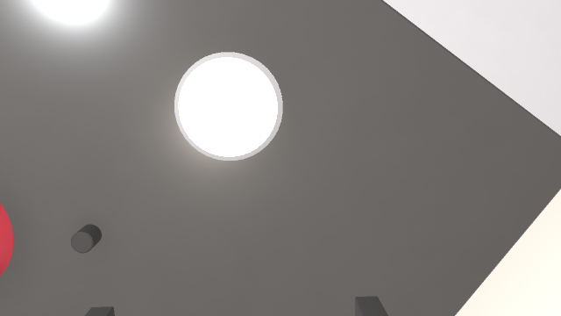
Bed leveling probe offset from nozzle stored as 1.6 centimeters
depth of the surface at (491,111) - 41 centimeters
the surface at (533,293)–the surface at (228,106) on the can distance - 52.7 centimeters
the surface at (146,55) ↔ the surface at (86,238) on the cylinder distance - 16.1 centimeters
